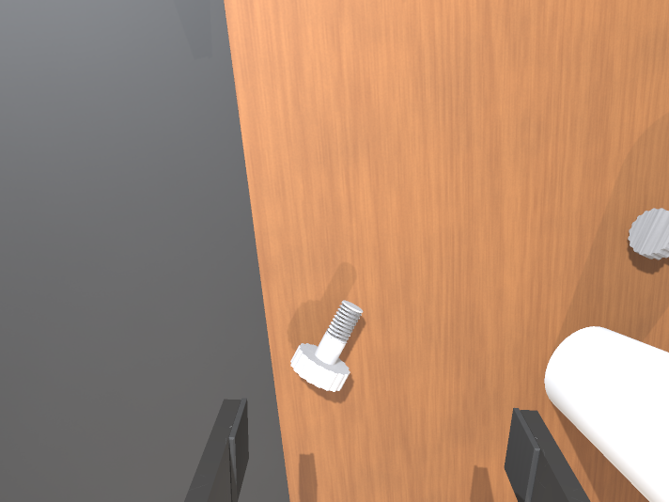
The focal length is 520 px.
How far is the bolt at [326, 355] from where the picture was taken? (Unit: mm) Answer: 211 mm
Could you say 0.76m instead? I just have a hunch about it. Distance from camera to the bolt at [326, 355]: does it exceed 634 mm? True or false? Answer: false
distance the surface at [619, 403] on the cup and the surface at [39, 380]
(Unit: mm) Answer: 236 mm
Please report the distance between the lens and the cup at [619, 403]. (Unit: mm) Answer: 223 mm
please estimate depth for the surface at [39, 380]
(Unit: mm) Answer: 197 mm
